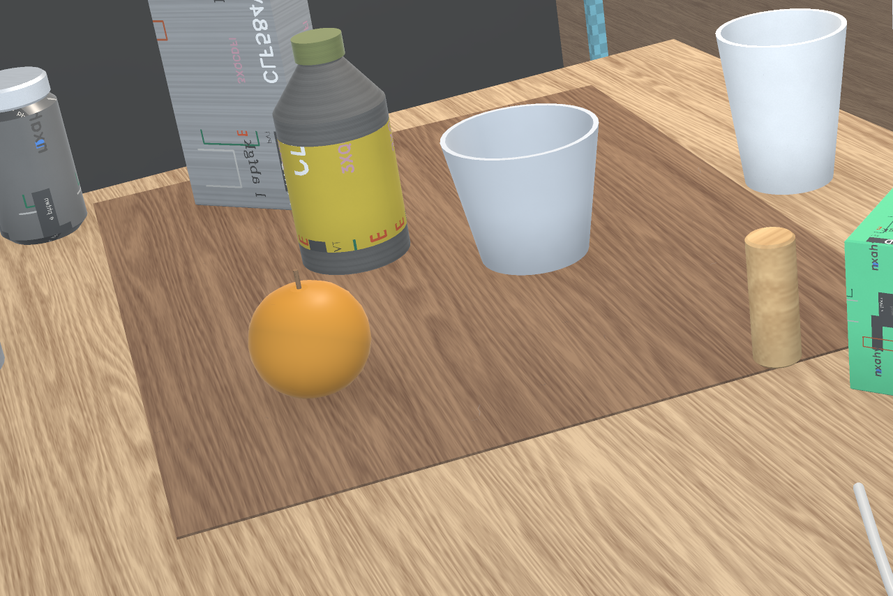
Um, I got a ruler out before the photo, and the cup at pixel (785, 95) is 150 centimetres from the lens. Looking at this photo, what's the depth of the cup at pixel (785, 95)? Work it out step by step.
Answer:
Depth ≈ 150.0 cm (as stated)
So the depth is 150.0 cm.
